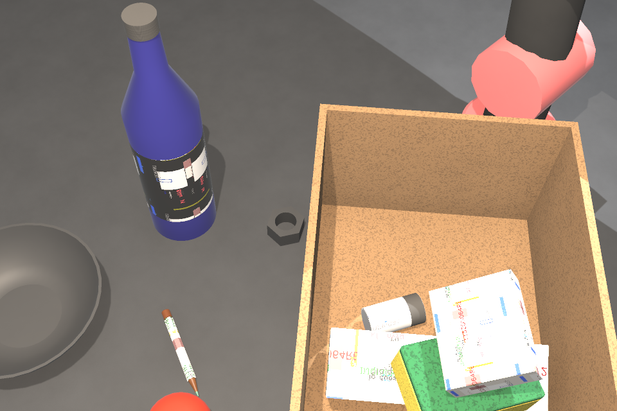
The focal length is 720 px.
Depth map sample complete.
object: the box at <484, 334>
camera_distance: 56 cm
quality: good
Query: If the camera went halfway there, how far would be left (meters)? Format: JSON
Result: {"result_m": 0.28}
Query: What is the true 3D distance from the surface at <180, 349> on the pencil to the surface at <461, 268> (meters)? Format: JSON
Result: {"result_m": 0.305}
